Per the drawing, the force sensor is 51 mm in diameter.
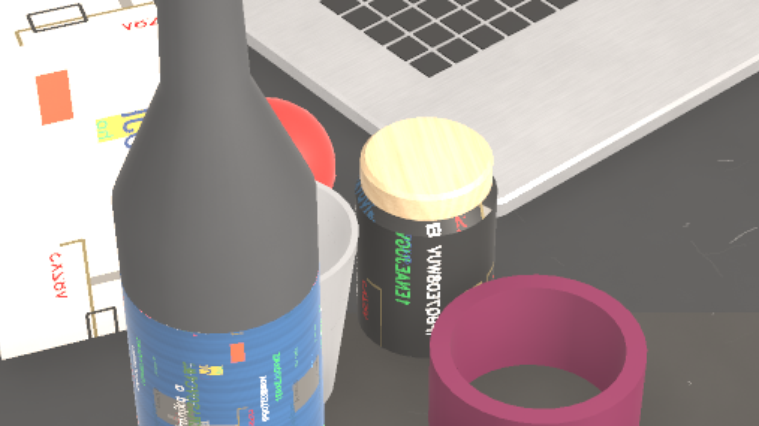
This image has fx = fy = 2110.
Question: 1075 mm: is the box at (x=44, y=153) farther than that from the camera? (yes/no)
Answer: No.

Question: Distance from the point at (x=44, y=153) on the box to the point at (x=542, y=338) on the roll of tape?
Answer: About 240 mm.

